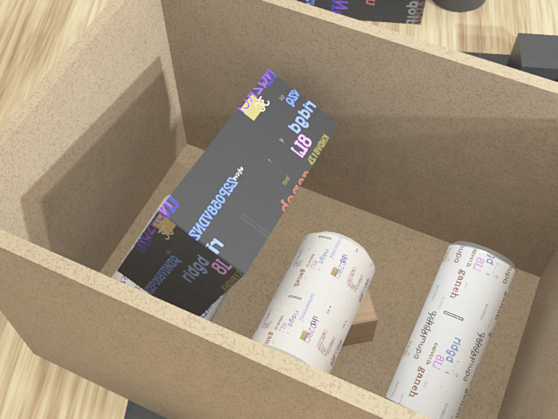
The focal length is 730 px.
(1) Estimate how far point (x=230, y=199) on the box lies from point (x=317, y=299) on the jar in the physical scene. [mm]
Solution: 102
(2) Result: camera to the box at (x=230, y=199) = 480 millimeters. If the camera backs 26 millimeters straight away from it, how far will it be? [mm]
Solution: 506
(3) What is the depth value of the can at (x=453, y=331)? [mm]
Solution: 521
